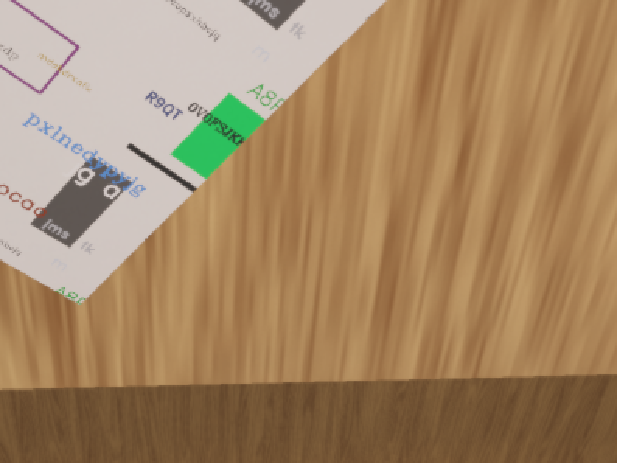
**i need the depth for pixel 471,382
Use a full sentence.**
The z-distance from the camera to pixel 471,382 is 65.2 inches.

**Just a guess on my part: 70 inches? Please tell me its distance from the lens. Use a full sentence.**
In camera coordinates, pixel 471,382 has a depth of 65.2 inches.

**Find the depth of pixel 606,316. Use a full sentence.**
The distance from the camera to pixel 606,316 is 15.3 inches.

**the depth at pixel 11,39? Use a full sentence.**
Pixel 11,39 has a depth from the camera of 11.2 inches.

